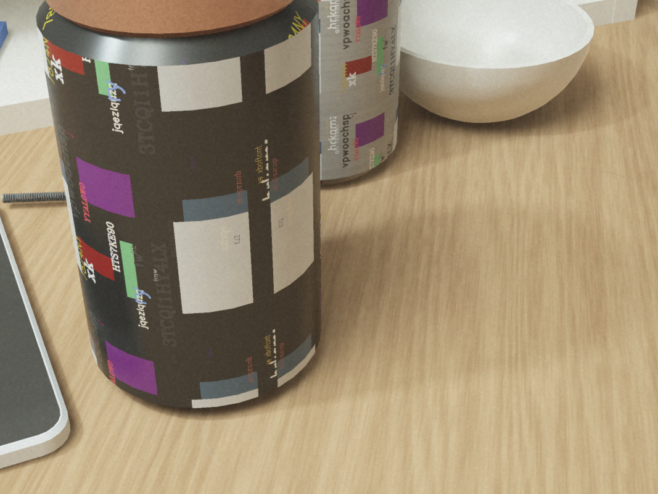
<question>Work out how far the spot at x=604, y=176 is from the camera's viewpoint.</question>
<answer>43.7 cm</answer>
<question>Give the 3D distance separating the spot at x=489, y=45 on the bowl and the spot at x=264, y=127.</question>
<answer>26.6 cm</answer>
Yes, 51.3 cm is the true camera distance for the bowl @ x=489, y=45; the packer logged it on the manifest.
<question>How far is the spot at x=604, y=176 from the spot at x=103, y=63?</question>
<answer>24.7 cm</answer>
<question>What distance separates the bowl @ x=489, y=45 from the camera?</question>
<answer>51.3 cm</answer>
